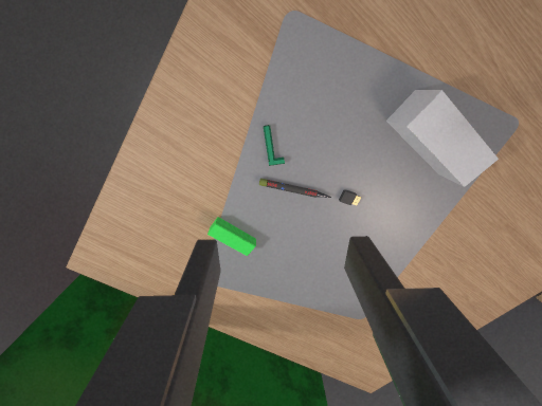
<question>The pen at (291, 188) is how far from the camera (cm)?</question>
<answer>That's 32.4 cm.</answer>
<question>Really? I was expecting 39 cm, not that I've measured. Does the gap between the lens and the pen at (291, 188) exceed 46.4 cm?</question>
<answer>no</answer>
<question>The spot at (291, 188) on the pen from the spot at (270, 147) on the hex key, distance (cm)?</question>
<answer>Roughly 6.5 cm.</answer>
